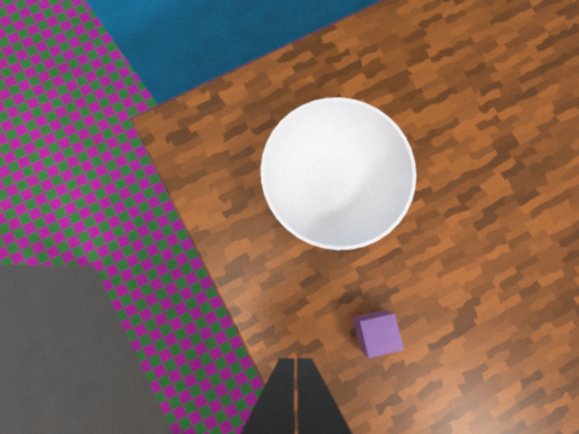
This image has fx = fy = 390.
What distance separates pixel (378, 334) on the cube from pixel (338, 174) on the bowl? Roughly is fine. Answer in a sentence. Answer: The straight-line distance between pixel (378, 334) on the cube and pixel (338, 174) on the bowl is 17cm.
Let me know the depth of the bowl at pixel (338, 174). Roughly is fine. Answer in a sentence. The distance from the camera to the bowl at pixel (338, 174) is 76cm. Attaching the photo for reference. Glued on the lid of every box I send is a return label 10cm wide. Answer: The bowl at pixel (338, 174) sits 76cm from the camera.
